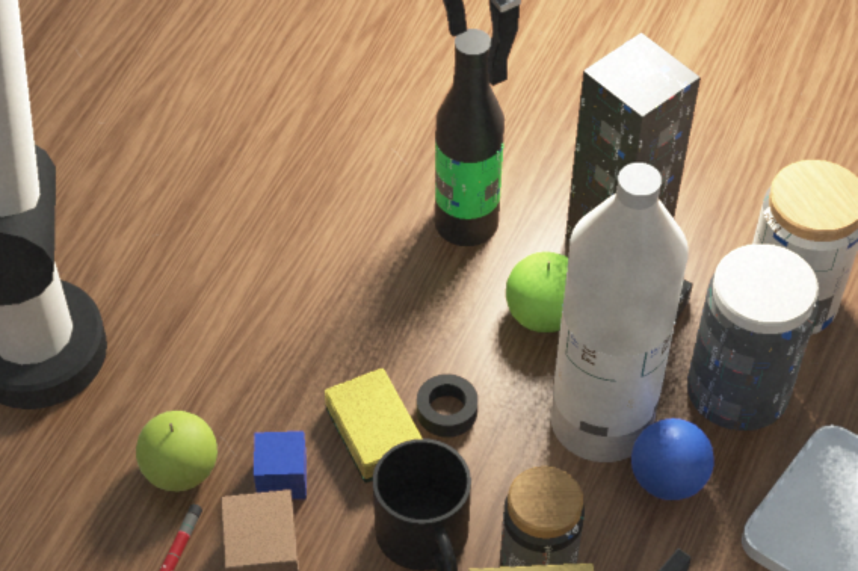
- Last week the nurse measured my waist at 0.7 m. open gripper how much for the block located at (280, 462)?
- 0.04 m
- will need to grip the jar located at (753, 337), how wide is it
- 0.09 m
